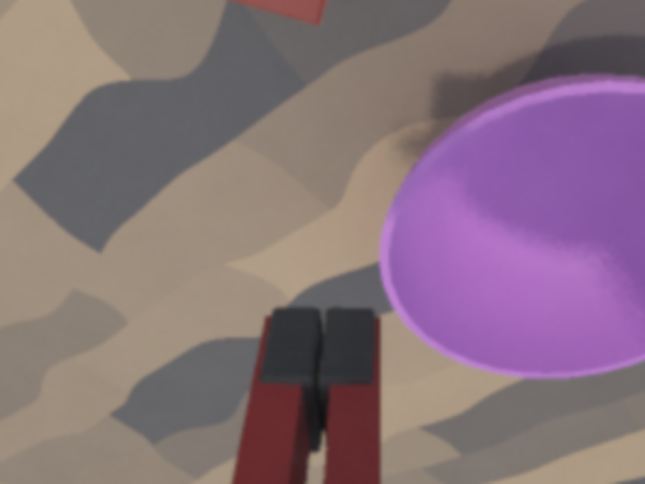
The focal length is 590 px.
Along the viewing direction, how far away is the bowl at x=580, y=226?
23.2 cm.
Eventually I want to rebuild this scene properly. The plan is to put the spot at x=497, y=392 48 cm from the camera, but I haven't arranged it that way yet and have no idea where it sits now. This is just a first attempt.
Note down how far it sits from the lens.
31.4 cm.
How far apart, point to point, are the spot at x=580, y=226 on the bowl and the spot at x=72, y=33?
20.3 cm.
